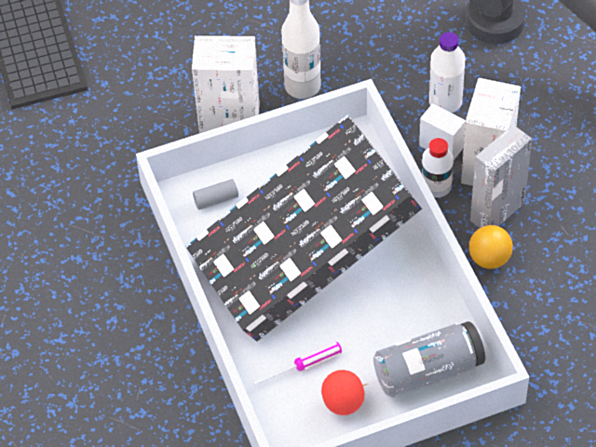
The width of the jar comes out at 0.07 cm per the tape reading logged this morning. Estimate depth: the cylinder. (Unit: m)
3 m.

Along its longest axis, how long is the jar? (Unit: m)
0.16 m.

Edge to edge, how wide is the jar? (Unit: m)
About 0.07 m, going by the photo. Is 0.07 cm a typo?

